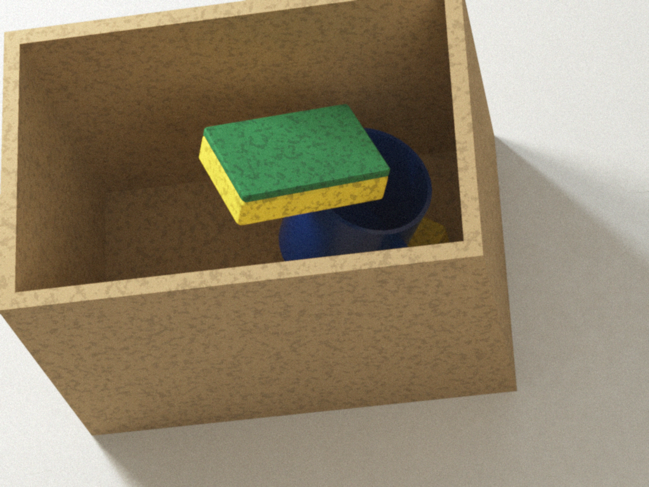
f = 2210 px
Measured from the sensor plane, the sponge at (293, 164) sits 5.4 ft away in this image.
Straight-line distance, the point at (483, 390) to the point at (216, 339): 0.8 ft.
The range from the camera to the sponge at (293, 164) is 5.4 ft.
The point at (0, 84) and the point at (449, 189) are 1.4 ft apart.
